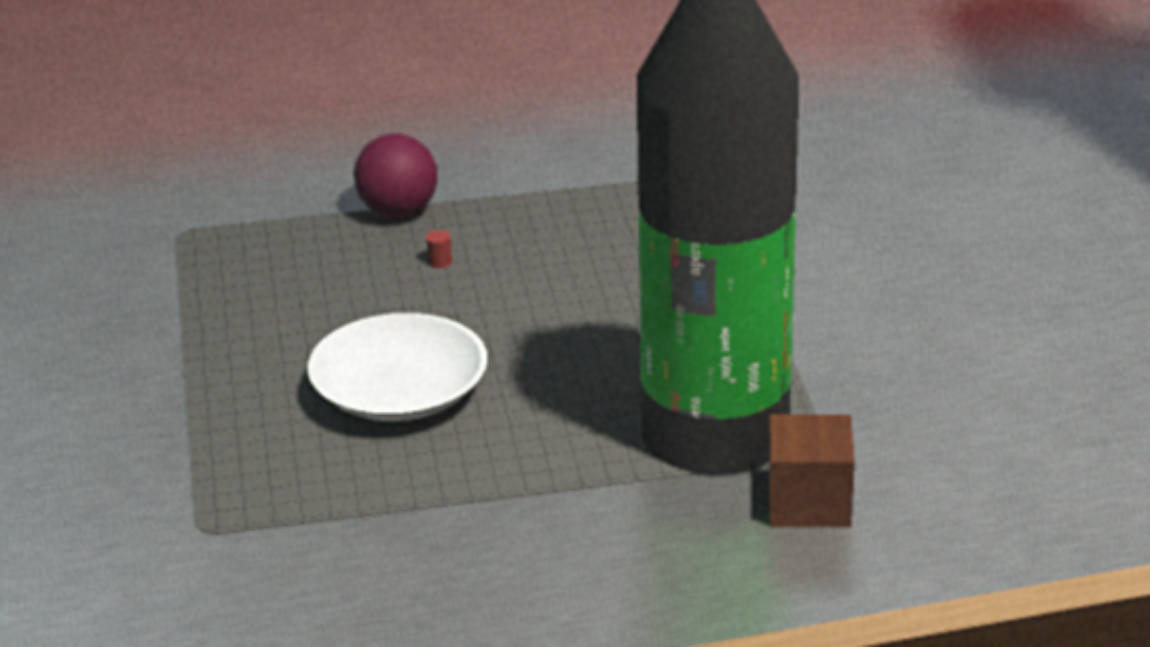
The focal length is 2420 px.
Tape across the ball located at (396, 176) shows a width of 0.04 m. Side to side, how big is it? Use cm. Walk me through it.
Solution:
Actual size = 4.0 cm (as stated)
So the width is 4.0 cm.
